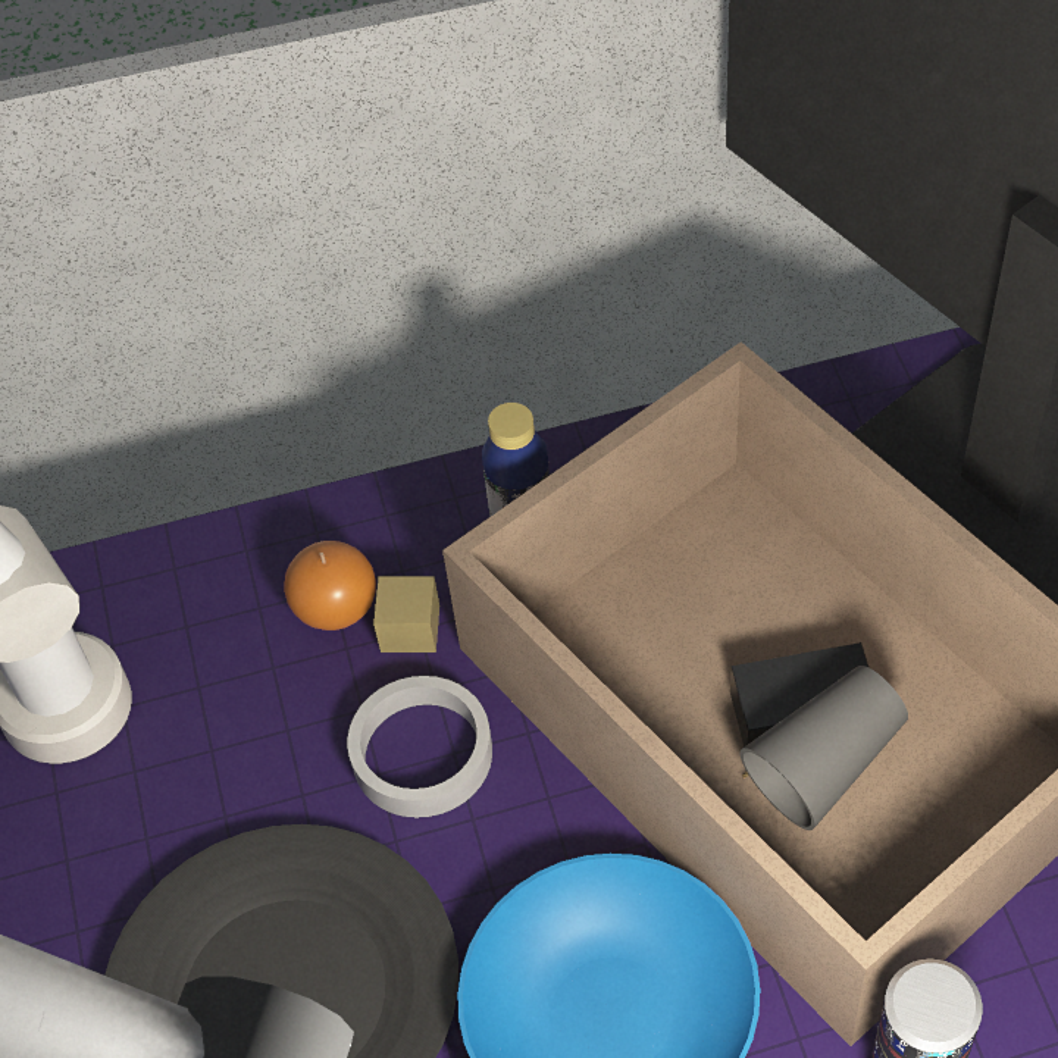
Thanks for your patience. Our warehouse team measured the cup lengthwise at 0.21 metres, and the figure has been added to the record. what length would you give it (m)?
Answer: 0.21
